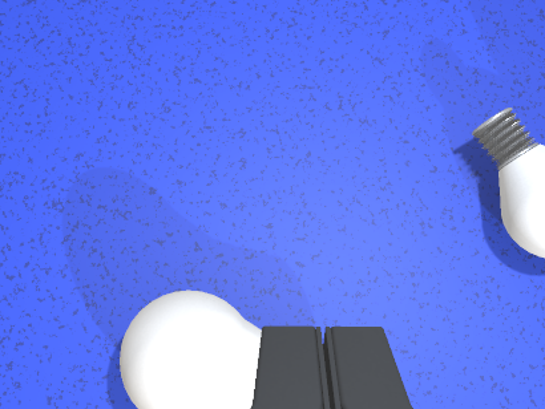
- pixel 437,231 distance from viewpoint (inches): 11
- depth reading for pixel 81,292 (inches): 10
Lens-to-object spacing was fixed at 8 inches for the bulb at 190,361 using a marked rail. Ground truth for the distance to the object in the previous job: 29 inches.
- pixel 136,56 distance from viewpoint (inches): 11
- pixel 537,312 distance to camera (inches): 10
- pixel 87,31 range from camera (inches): 11
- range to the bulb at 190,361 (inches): 8
